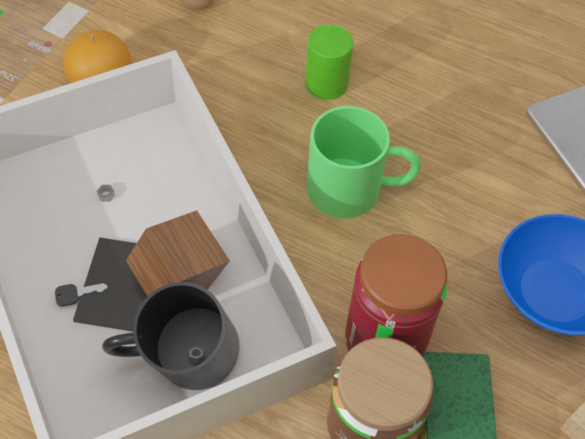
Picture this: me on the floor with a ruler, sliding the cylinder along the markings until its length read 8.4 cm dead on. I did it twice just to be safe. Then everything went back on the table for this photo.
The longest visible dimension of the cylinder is 8.4 cm.
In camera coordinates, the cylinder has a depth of 101.2 cm.
